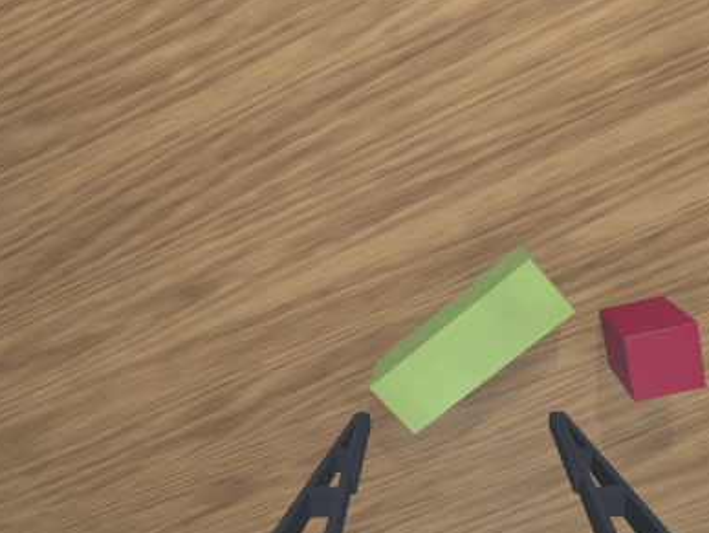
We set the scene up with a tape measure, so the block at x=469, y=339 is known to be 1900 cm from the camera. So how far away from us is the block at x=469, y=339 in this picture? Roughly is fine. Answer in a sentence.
1900 cm can't be right. It looks like about 21 cm.
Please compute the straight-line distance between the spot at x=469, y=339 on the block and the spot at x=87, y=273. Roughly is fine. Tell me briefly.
Looks like 20 cm.
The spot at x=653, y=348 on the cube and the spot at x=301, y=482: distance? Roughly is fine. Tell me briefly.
21 cm
